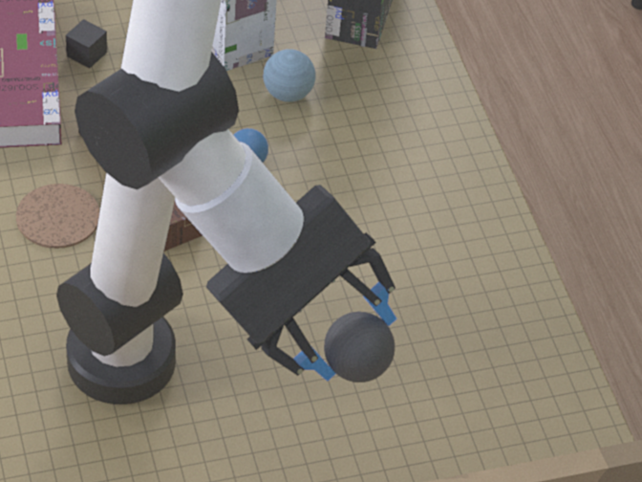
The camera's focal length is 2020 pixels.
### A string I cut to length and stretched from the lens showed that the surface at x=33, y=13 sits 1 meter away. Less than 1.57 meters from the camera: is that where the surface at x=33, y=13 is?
yes

